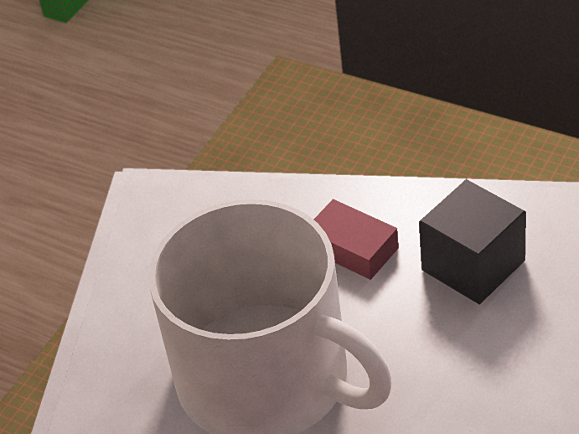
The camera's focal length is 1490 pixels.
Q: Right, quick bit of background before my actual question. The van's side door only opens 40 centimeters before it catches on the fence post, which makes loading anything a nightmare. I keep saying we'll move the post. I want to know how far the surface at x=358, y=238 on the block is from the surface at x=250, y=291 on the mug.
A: Just about 6 centimeters.
